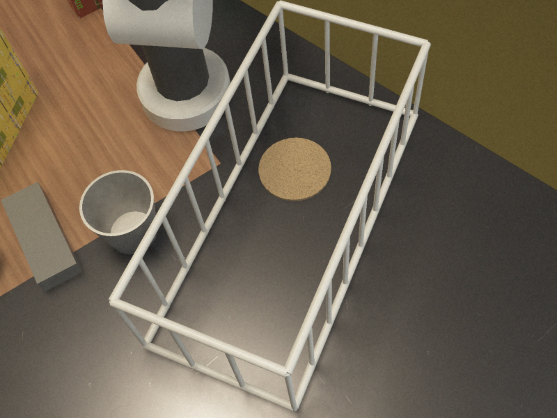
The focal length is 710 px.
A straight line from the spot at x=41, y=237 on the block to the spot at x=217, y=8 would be 422 mm long.
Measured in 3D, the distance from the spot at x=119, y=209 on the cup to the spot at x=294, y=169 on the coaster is 221 mm.
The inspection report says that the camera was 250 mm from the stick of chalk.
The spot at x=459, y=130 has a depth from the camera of 1768 mm.
